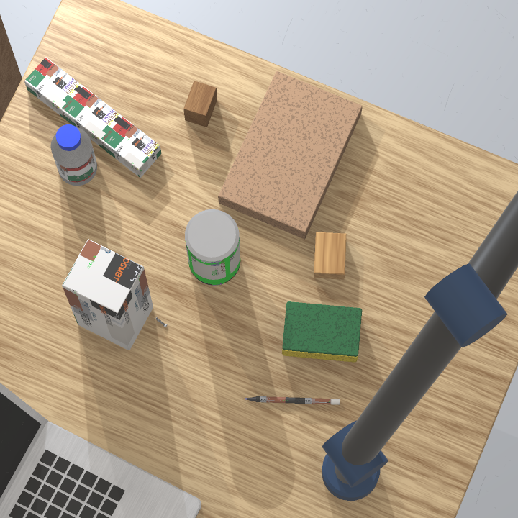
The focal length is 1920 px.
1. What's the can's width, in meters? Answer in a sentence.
I'd estimate 0.06 m.
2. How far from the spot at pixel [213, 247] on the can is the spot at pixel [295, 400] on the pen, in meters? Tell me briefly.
Roughly 0.22 m.
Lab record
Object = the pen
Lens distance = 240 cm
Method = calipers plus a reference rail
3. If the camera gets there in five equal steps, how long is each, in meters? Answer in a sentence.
That would be 0.48 m.
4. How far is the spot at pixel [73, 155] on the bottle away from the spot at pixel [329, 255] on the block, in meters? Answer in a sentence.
I get 0.35 m.
